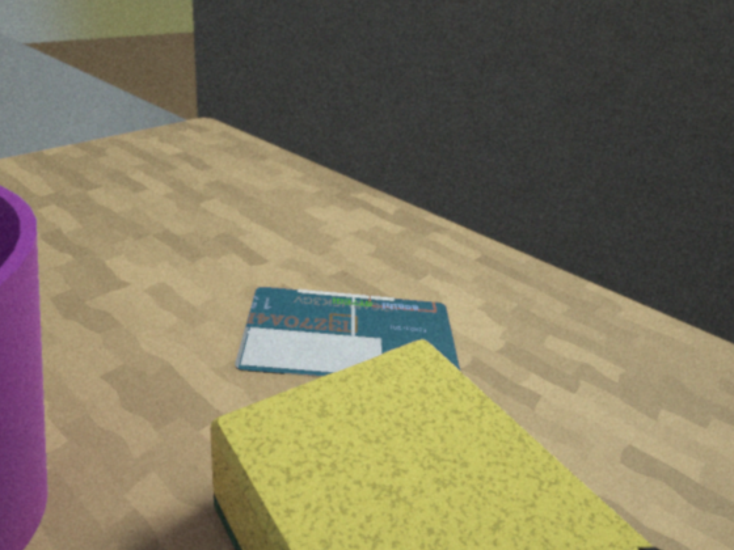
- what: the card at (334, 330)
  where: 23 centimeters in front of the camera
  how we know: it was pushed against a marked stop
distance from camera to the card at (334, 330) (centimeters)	23
